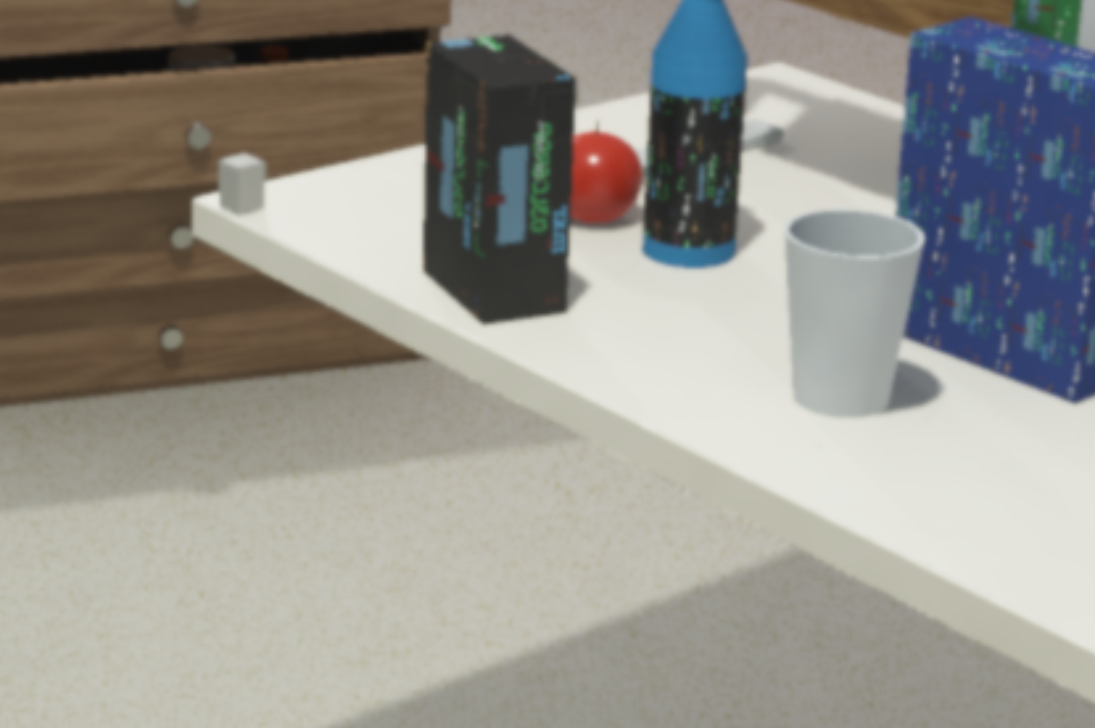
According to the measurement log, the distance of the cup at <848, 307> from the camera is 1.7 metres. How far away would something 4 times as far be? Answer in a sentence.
That comes to 6.8 metres.
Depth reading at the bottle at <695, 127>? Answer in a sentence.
That's 1.93 metres.
